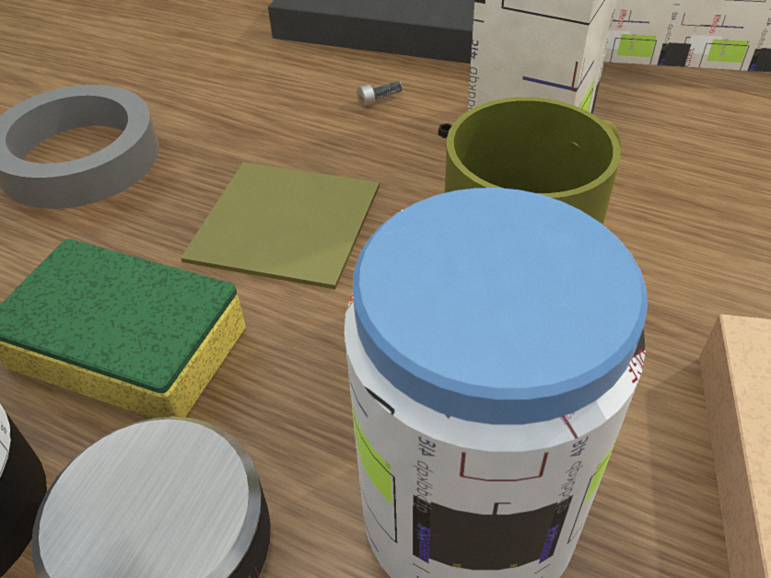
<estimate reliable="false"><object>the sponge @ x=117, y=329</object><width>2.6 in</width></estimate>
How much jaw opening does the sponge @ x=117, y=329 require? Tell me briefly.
Approximately 2.9 in.

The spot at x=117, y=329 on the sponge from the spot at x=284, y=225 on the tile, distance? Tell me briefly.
Straight line: 4.9 in.

